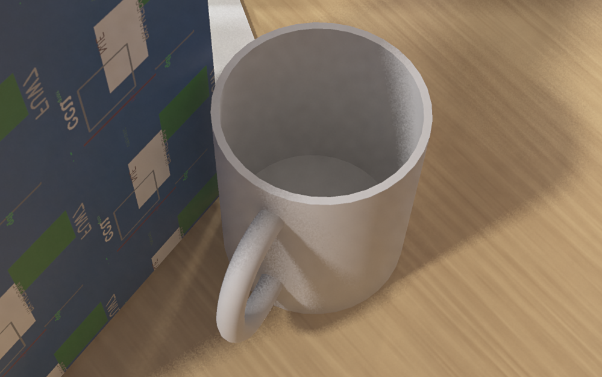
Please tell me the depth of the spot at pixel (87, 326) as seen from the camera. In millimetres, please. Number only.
379
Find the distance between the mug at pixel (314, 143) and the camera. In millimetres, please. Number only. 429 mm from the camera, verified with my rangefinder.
429
